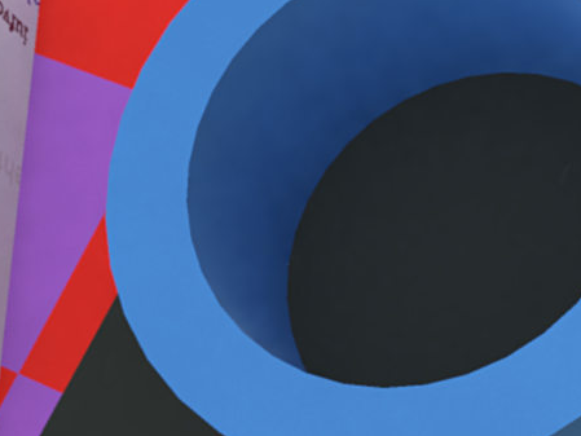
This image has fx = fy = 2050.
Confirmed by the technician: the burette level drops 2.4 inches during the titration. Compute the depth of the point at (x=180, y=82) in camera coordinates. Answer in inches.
~13.6 inches
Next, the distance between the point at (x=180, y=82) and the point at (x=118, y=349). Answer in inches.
~2.5 inches
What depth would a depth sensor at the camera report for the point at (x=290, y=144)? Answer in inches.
~14.6 inches
